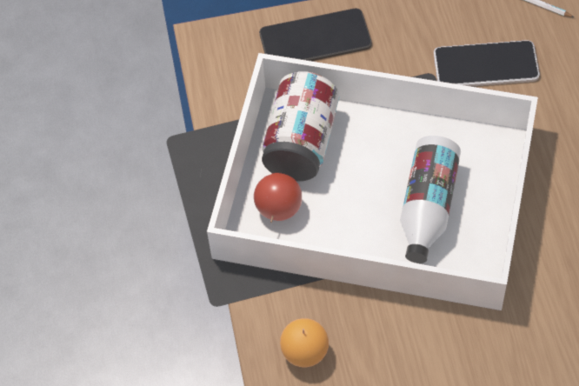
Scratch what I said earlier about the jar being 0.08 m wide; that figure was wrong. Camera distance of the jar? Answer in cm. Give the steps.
Actual span ≈ 8.4 cm
Edges: (270, 117), (329, 133)
Span in pixels = √((329 - 270)² + (133 - 117)²) = 61 px
Focal length ≈ 1420 px
Distance from the camera = focal length · actual span / span in pixels = 1420 · 8.4 / 61 = 195.5 cm
